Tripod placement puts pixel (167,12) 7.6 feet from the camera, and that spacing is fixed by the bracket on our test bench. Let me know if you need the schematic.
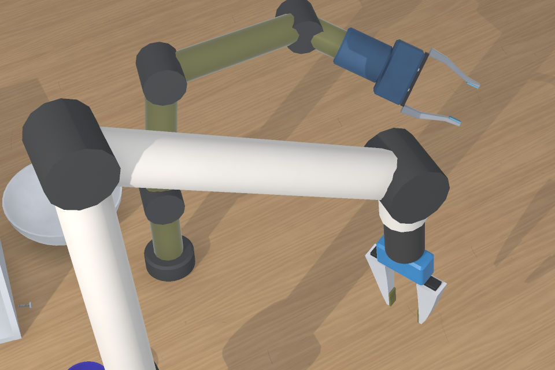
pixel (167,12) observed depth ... 7.6 feet
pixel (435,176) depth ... 4.1 feet
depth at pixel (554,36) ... 7.3 feet
